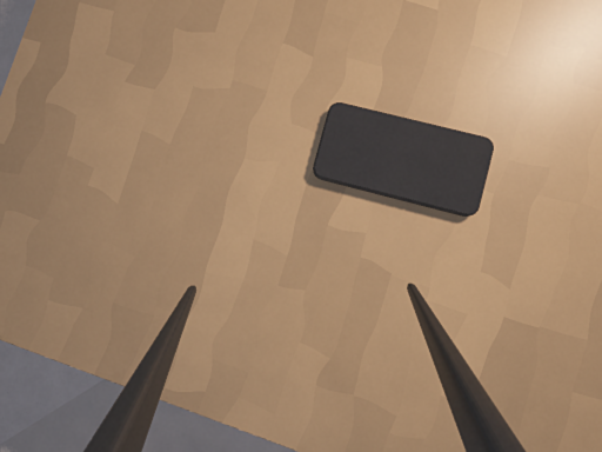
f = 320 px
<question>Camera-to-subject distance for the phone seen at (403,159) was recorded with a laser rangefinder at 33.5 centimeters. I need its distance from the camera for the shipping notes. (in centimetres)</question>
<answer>You said it's 33.5 centimeters.</answer>
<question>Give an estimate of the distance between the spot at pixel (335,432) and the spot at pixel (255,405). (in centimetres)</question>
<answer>I get 8.8 centimeters.</answer>
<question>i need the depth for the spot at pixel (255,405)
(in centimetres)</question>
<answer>The depth is 33.8 centimeters.</answer>
